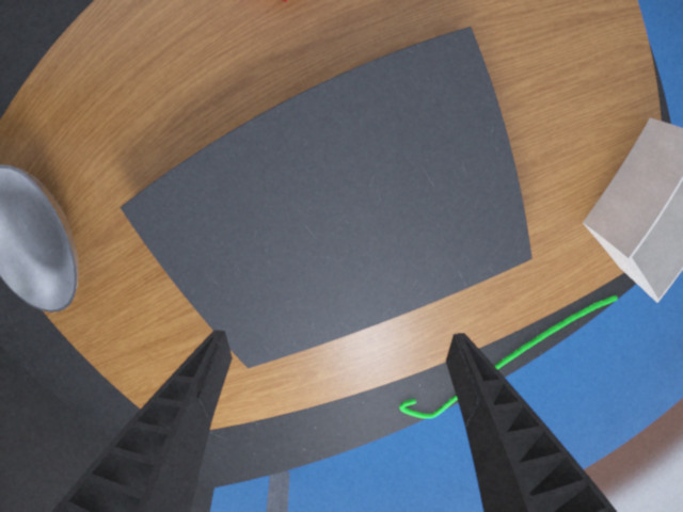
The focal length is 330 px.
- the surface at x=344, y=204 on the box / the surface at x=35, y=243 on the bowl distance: 0.298 meters
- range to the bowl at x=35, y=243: 0.223 meters
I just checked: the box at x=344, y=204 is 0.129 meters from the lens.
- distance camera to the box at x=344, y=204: 0.129 meters
